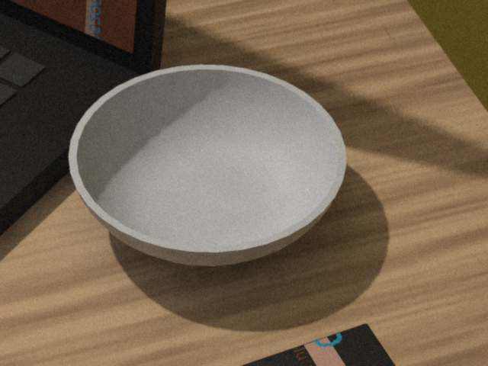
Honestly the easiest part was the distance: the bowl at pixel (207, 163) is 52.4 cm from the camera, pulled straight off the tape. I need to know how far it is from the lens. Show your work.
Distance from the camera = 52.4 cm (your figure)
No estimate is needed, so the answer is 52.4 cm.
